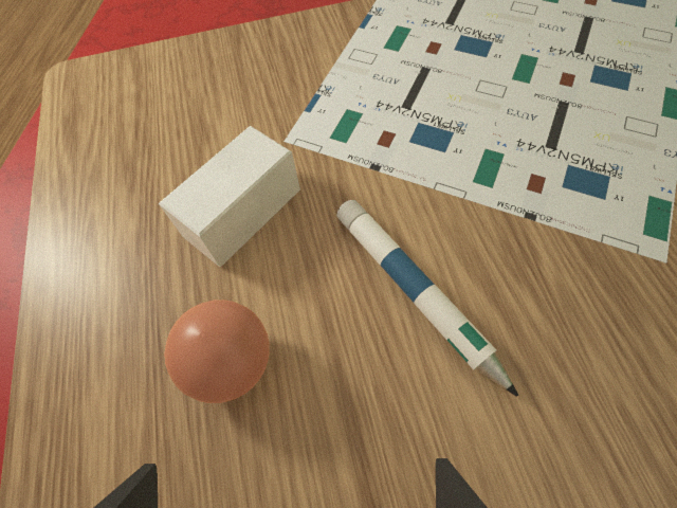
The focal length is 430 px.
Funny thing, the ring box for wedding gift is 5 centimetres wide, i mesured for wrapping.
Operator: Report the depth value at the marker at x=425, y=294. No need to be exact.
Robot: 19 centimetres
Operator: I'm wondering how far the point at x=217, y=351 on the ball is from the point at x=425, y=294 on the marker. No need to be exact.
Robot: 9 centimetres
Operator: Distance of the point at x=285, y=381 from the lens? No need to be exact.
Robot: 19 centimetres
